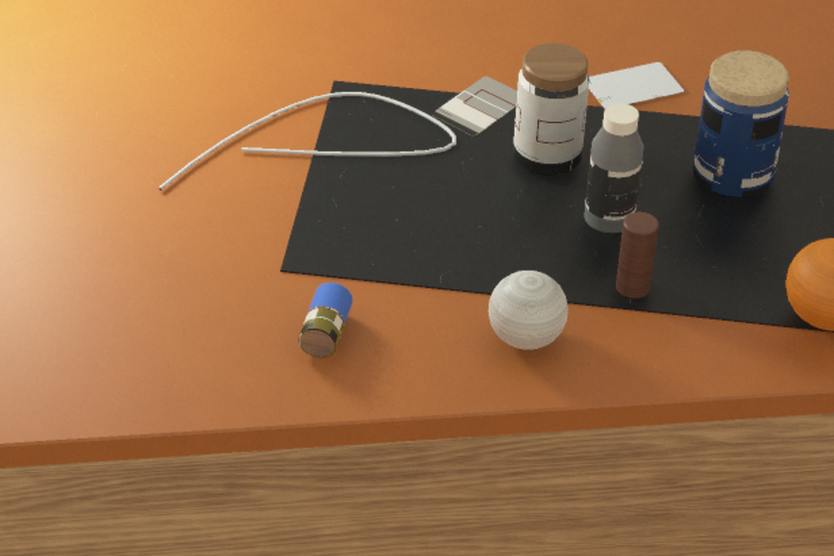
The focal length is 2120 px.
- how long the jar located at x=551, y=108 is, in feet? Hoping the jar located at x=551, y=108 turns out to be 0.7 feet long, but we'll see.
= 0.4
